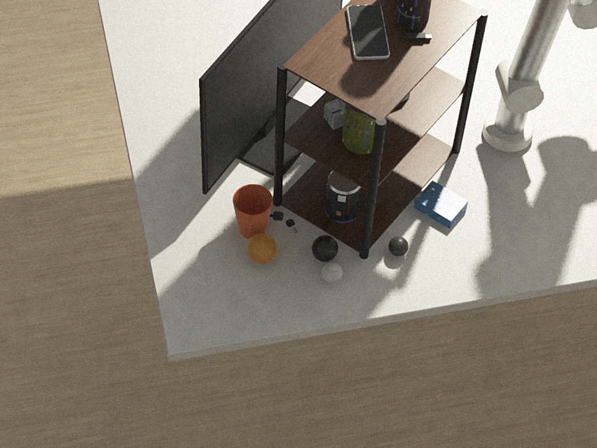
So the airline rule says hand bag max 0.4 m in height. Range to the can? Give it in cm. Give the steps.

Actual size ≈ 7.2 cm
Endpoints: (326, 195), (359, 199)
Apparent size = sqrt((359 - 326)^2 + (199 - 195)^2) = 33 px
Focal length ≈ 1350 px
Depth = focal length * actual size / apparent size = 1350 * 7.2 / 33 = 294.5 cm
